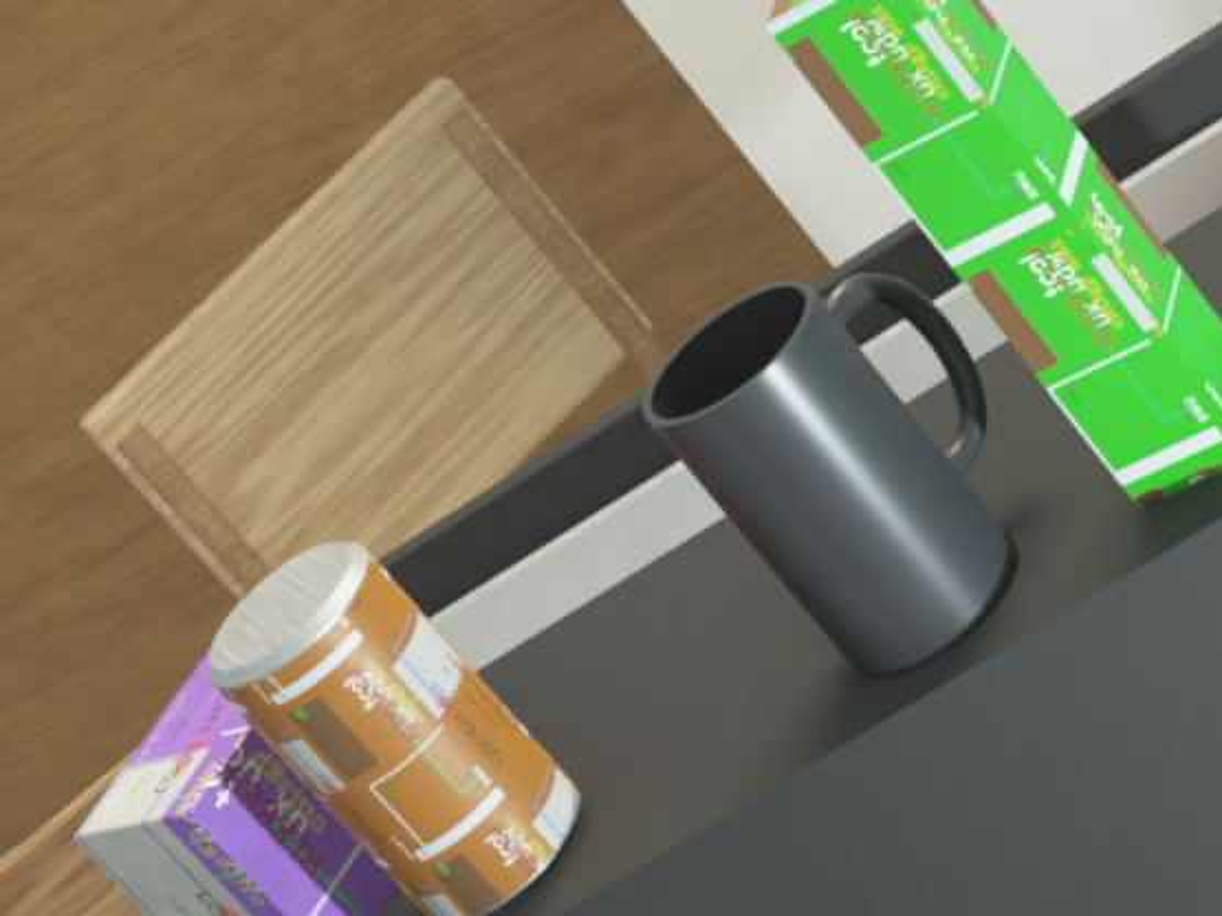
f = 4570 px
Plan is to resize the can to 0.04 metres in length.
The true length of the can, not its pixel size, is 0.13 metres.
